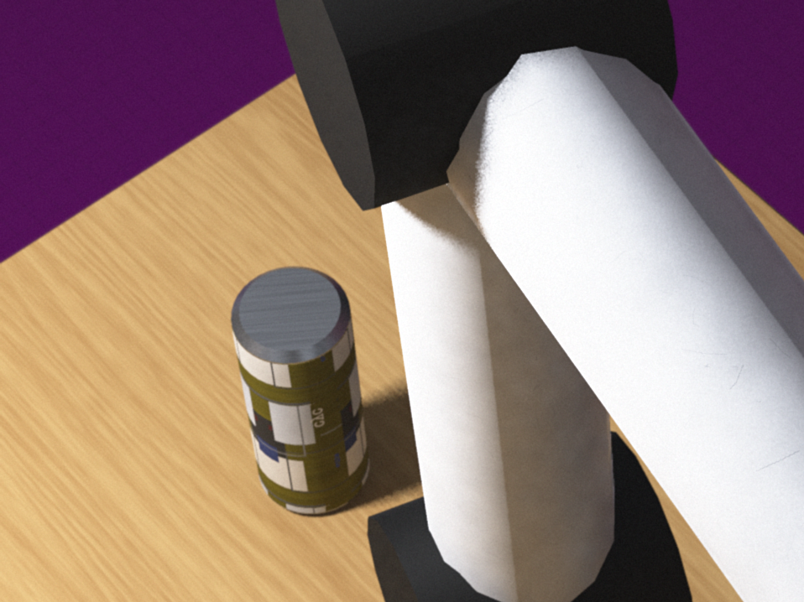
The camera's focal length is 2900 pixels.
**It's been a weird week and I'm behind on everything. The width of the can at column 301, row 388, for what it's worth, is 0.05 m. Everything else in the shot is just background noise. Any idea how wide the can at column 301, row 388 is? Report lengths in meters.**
0.05 m

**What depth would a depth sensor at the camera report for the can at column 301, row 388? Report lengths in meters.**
1.24 m

